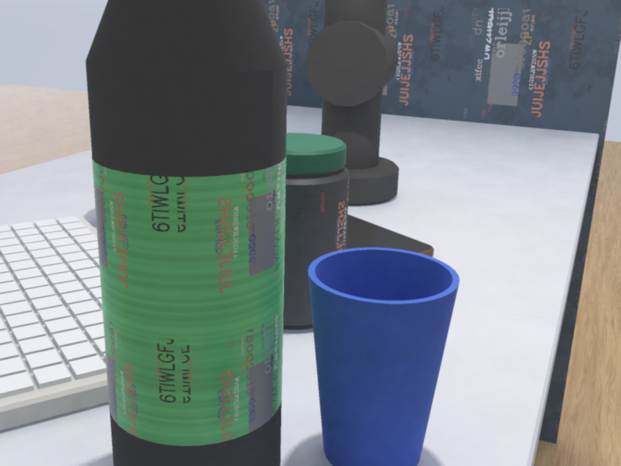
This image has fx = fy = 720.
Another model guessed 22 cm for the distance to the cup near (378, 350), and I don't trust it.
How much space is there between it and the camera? The cup near (378, 350) sits 30.2 cm from the camera.
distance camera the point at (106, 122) Relative to the camera, the point at (106, 122) sits at a depth of 25.5 cm.
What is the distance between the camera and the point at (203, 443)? The distance from the camera to the point at (203, 443) is 28.7 cm.
